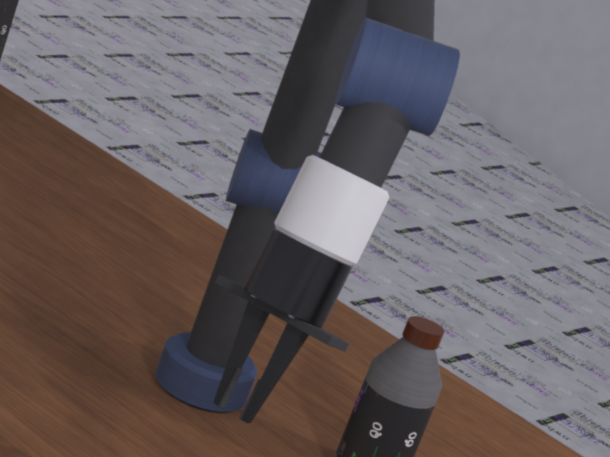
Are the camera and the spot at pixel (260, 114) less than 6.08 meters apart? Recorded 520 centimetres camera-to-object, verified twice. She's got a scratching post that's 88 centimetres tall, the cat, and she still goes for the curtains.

yes

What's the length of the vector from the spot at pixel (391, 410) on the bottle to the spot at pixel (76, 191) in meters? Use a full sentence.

From the spot at pixel (391, 410) on the bottle to the spot at pixel (76, 191) it is 0.54 meters.

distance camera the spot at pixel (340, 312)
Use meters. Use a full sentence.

Relative to the camera, the spot at pixel (340, 312) sits at a depth of 2.02 meters.

